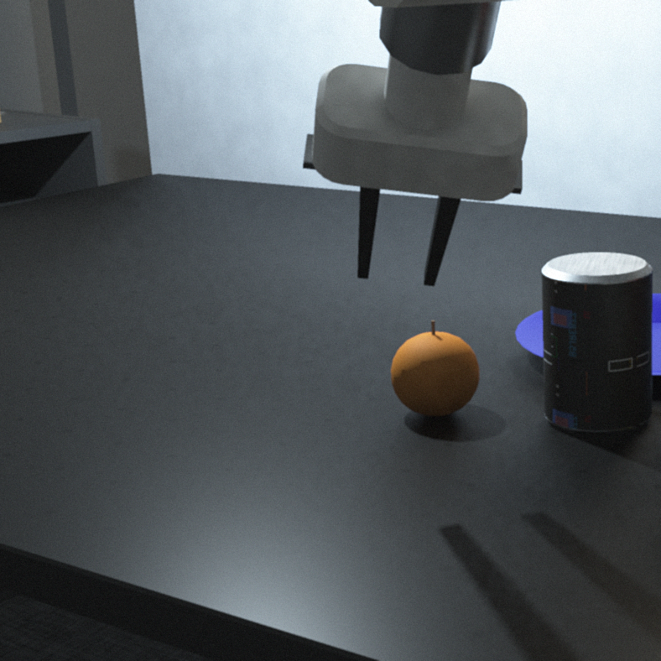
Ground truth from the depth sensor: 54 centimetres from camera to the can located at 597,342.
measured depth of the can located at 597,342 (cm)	54
